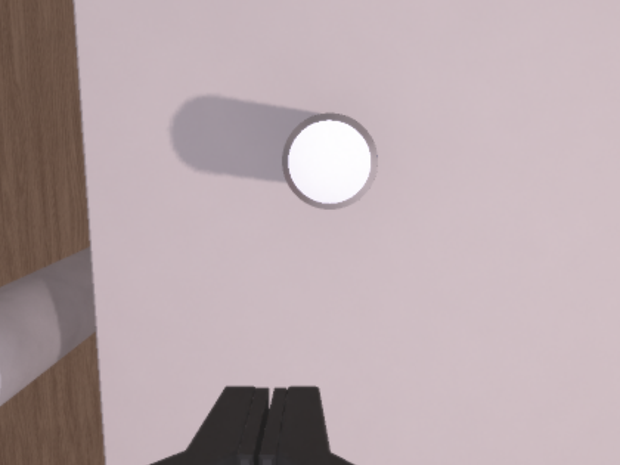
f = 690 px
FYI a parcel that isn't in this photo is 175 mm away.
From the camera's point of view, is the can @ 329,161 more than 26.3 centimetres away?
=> Yes
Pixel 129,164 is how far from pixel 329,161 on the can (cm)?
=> About 20.6 centimetres
